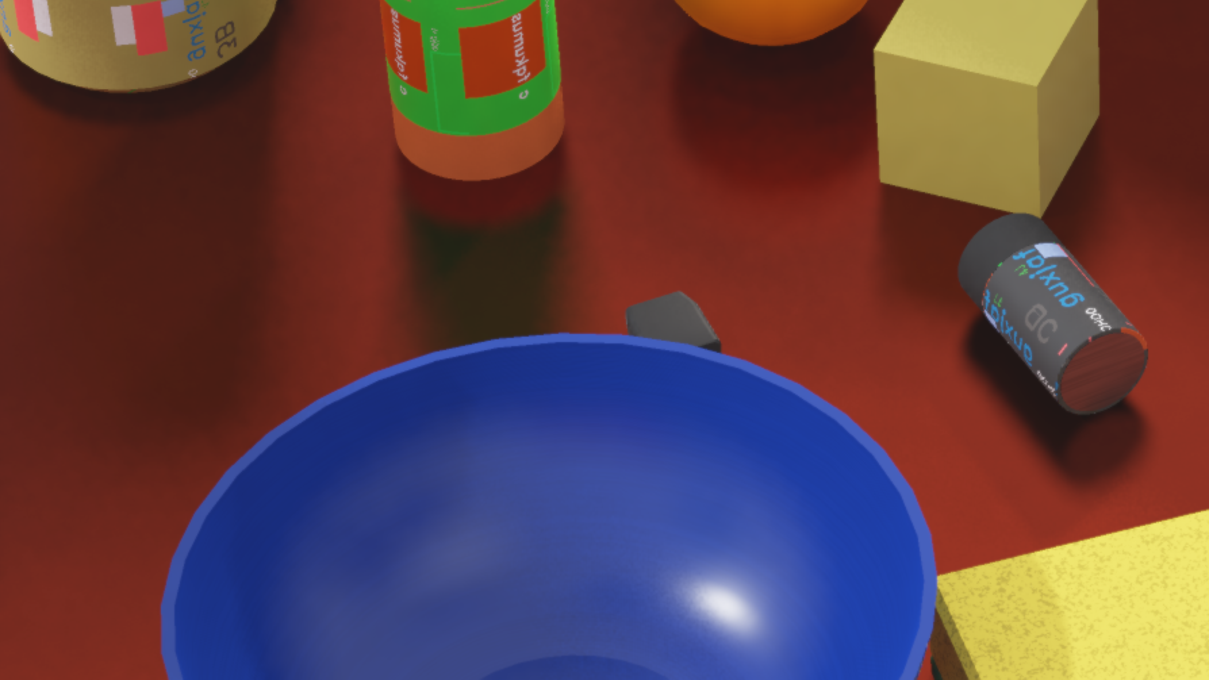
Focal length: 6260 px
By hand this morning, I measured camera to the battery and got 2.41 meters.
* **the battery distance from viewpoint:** 2.41 meters
